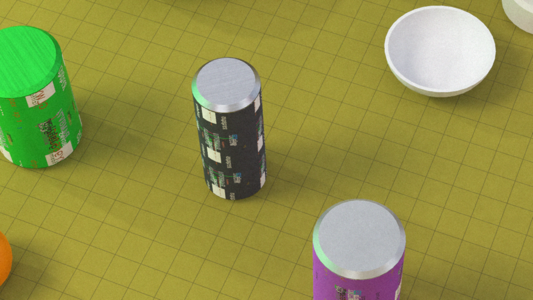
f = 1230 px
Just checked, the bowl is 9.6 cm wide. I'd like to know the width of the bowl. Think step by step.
Actual size = 9.6 cm (your figure)
So the width is 9.6 cm.
